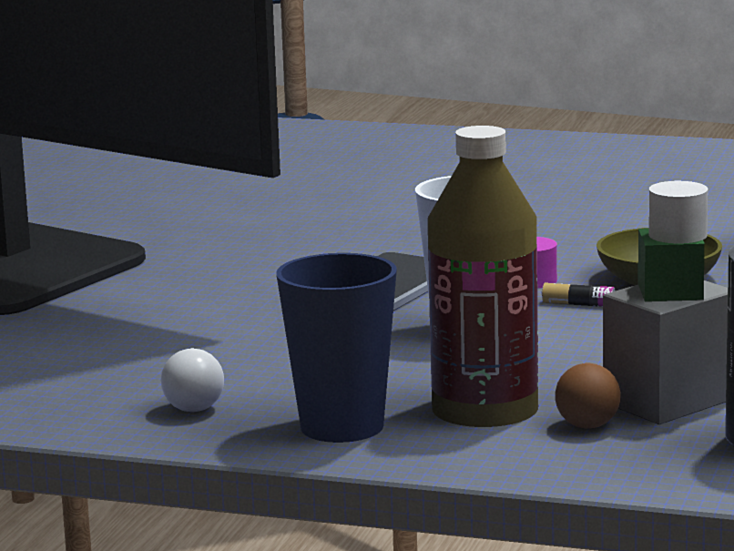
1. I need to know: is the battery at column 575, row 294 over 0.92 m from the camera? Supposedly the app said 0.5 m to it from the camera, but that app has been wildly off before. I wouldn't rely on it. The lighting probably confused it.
Yes
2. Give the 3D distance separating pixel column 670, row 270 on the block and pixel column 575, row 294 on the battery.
0.23 m
